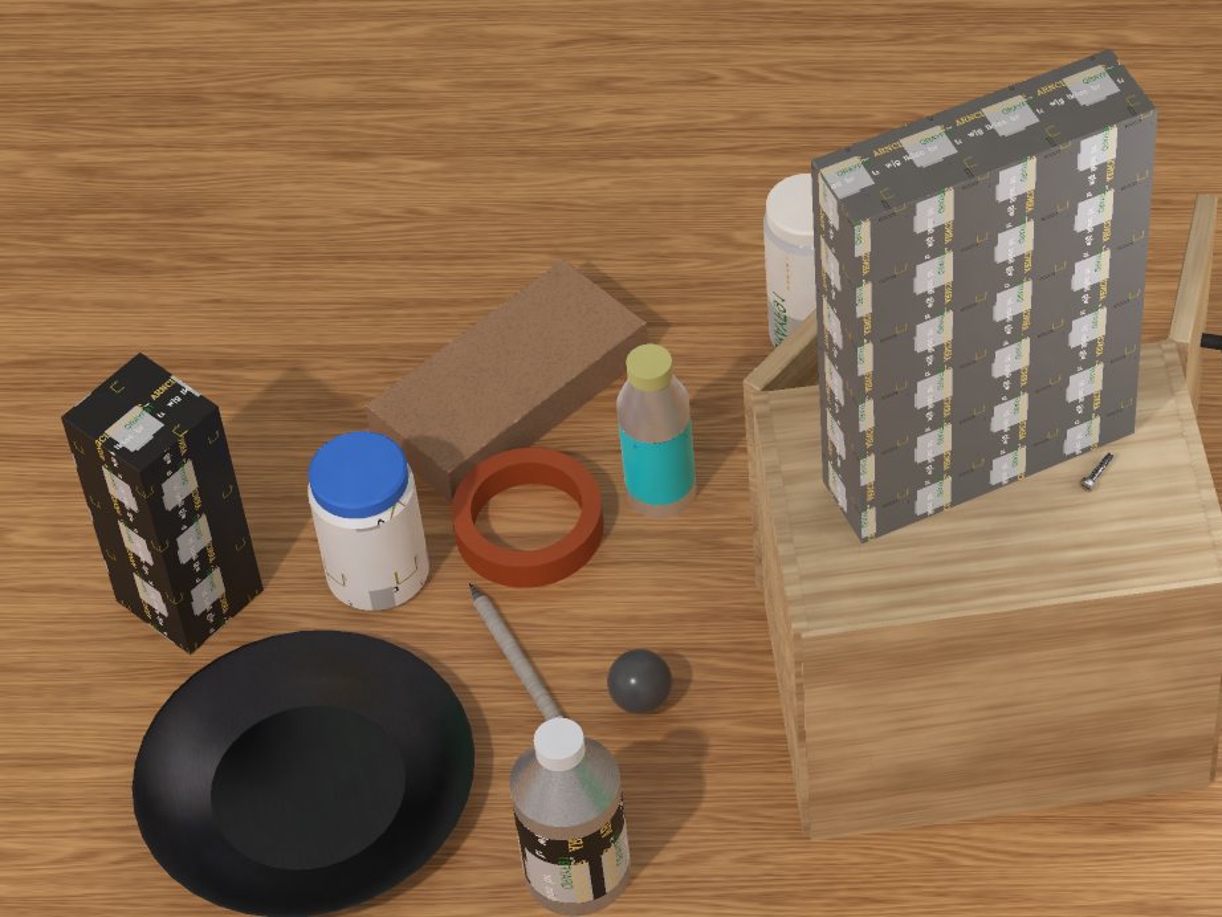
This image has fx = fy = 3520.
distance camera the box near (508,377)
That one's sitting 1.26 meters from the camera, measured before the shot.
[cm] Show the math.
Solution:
Depth ~ 126.0 cm (as stated)
Answer: 126.0 cm
